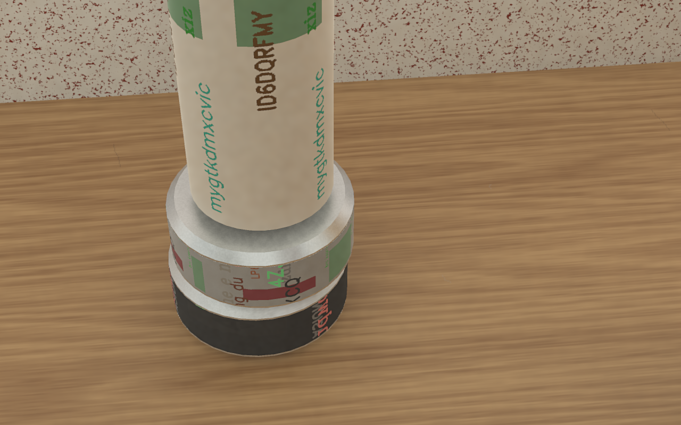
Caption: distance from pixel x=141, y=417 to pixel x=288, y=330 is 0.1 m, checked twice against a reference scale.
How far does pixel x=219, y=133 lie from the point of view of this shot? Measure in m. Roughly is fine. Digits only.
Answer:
0.57
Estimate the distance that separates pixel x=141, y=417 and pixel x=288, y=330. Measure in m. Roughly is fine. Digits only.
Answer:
0.1
